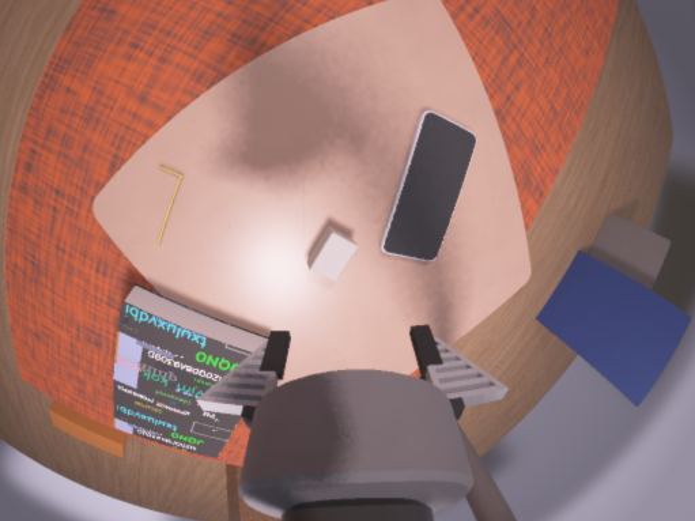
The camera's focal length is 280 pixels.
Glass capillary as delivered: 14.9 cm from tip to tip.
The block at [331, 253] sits 25.6 cm from the camera.
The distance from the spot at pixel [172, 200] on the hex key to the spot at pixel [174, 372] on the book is 17.6 cm.
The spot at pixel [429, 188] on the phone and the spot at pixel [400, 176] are 3.2 cm apart.
